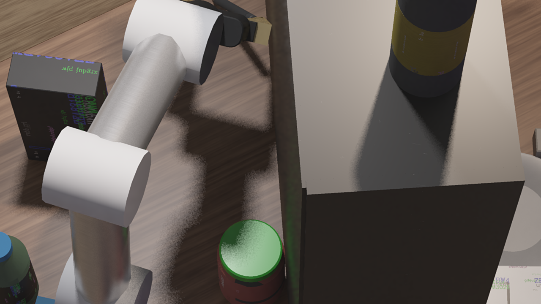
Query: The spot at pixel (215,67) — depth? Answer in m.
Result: 2.19 m
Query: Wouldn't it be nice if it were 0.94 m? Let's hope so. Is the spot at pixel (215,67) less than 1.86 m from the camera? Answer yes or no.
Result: No
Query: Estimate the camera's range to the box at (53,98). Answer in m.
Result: 1.98 m
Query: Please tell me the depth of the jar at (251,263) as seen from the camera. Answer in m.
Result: 1.99 m
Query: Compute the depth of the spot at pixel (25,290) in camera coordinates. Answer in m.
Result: 2.03 m
